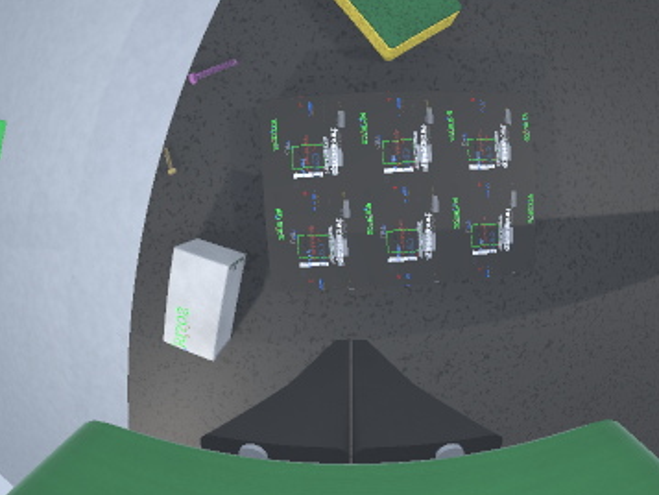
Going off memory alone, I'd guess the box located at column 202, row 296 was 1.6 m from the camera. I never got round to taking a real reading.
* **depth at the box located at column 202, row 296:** 0.24 m
